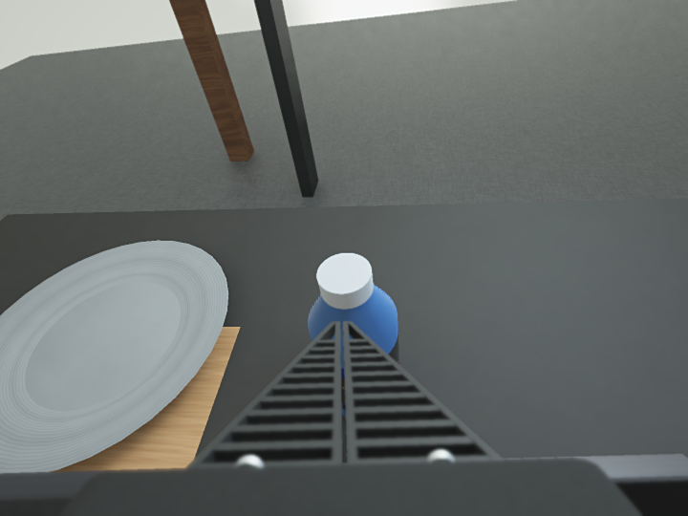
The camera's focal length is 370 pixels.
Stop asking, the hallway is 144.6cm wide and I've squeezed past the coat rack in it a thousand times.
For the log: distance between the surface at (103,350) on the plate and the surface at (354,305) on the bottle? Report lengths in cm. 28.3
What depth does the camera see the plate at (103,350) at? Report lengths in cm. 34.5
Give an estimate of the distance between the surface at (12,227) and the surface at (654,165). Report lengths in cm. 200.4
